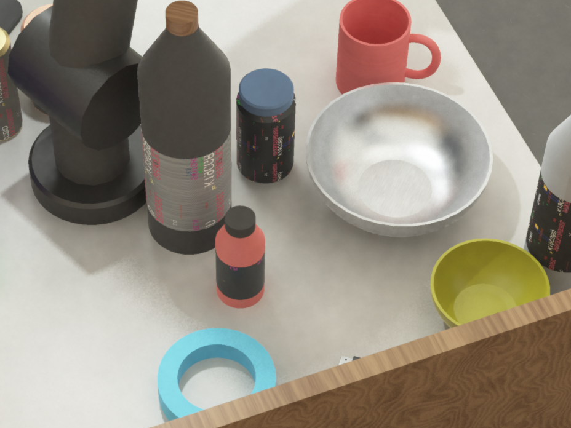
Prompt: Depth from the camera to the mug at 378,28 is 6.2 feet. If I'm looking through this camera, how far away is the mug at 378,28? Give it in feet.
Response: 6.2 feet

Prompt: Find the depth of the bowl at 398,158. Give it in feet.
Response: 6 feet

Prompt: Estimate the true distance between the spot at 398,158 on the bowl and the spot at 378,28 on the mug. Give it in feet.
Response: 0.5 feet

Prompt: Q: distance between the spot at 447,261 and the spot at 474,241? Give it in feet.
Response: 0.1 feet

